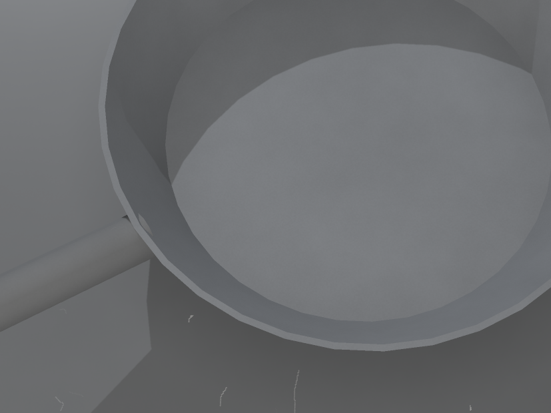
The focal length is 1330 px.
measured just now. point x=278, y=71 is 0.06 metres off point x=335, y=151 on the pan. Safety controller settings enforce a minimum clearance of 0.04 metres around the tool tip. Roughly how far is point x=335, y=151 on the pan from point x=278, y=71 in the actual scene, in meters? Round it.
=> 0.06 metres
